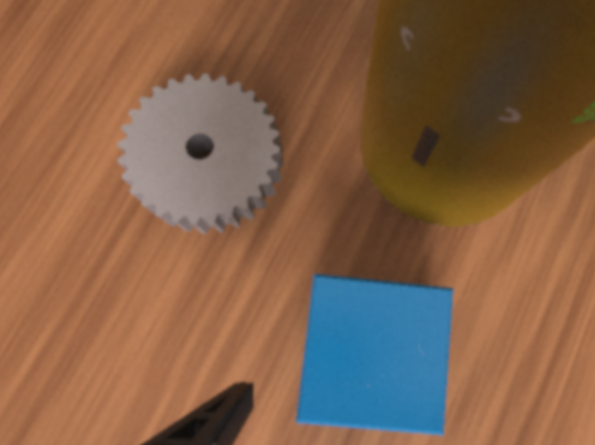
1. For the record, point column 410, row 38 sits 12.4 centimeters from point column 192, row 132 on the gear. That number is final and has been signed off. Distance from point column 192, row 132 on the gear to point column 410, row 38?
12.4 centimeters
